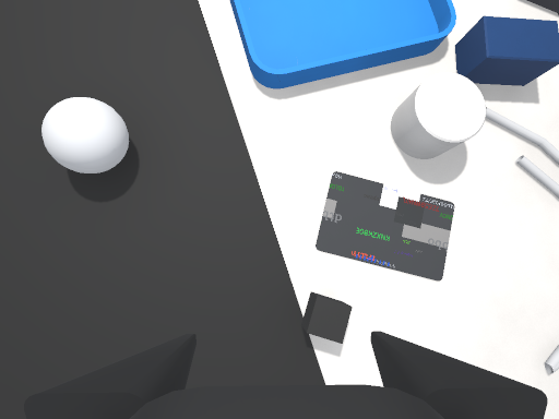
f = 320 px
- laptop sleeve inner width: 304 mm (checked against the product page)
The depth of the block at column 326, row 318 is 182 mm.
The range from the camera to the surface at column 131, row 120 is 211 mm.
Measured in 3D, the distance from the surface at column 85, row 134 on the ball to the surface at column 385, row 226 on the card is 183 mm.
